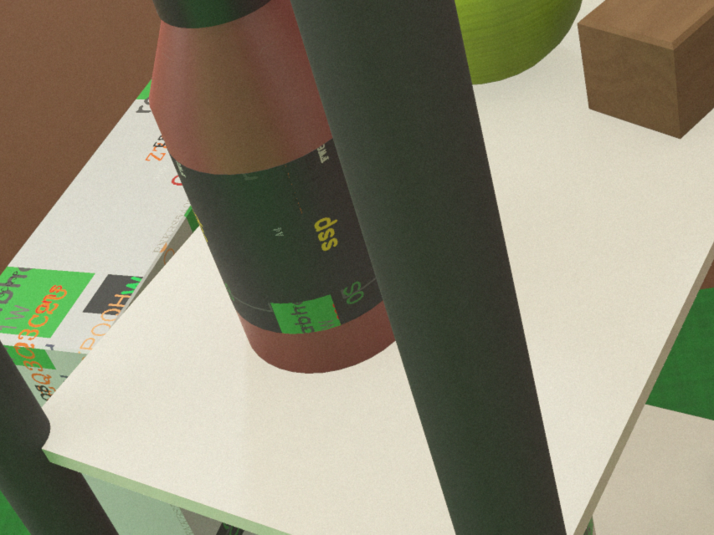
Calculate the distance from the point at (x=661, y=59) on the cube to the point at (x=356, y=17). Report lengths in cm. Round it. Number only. 21
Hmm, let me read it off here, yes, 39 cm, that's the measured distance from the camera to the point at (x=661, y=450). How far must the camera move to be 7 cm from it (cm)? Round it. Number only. 32
